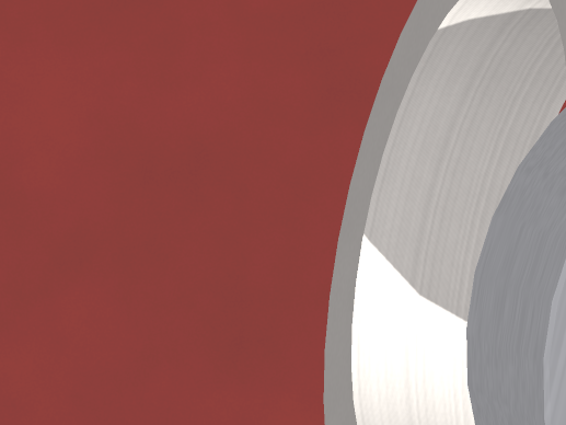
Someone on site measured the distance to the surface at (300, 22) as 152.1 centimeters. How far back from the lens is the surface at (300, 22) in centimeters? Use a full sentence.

The camera sees the surface at (300, 22) at a depth of 152.1cm.

